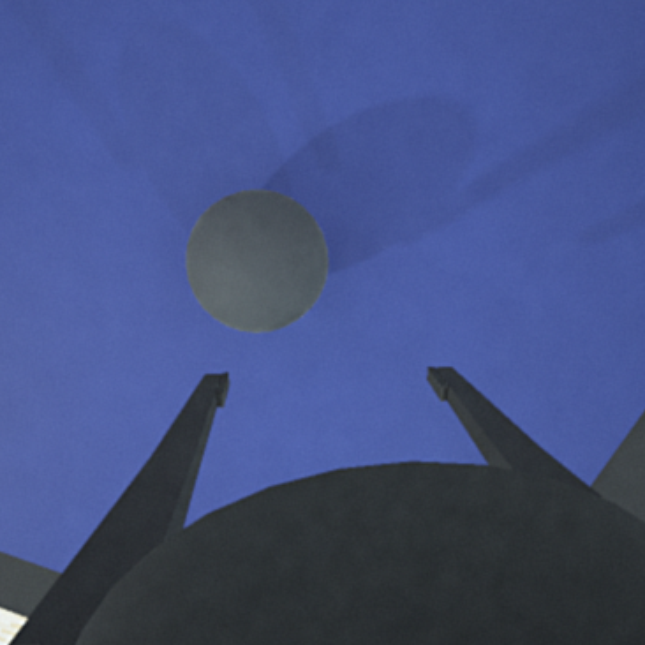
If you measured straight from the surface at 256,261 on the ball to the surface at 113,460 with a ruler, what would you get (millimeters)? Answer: 125 millimeters
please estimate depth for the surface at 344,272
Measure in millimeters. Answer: 183 millimeters
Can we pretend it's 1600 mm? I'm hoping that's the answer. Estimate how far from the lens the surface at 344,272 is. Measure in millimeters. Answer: 183 millimeters
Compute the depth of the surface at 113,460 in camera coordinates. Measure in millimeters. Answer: 203 millimeters
